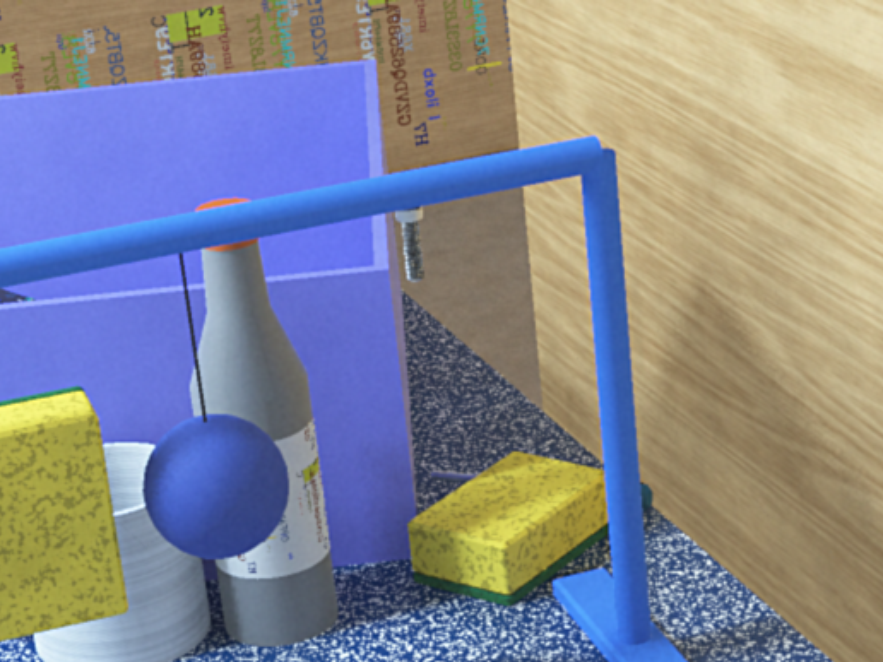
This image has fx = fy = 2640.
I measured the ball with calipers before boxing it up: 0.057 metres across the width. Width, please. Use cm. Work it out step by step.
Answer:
Actual size = 5.7 cm (as stated)
So the width is 5.7 cm.
